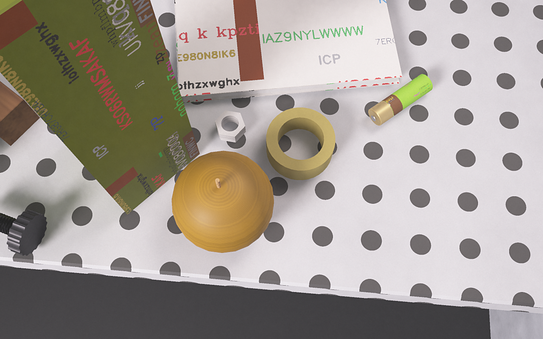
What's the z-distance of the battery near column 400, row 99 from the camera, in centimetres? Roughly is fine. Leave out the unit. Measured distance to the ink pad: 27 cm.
39
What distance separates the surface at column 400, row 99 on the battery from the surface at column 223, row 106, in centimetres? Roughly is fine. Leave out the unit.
13
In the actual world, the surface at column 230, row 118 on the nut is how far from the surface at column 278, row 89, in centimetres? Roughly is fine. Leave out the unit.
4
